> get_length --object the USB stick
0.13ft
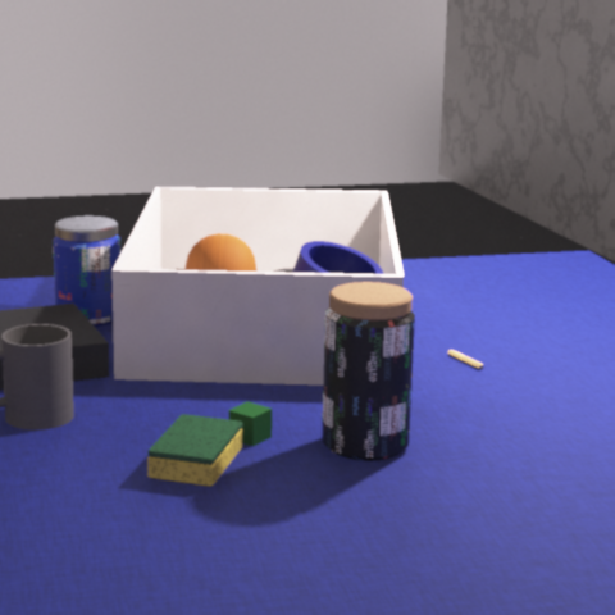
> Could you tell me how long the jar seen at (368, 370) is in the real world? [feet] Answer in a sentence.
My estimate is 0.5ft.
